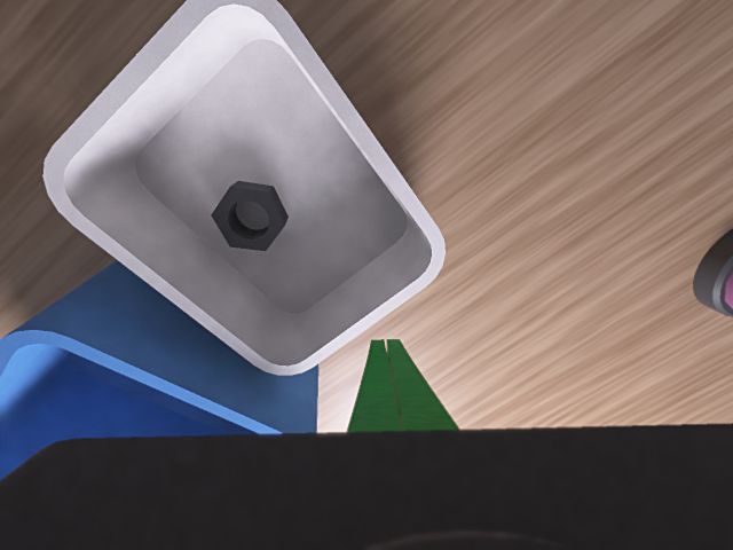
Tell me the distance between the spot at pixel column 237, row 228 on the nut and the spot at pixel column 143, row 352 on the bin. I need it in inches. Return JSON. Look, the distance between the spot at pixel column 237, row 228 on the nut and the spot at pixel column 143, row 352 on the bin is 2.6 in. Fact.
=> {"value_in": 2.6}
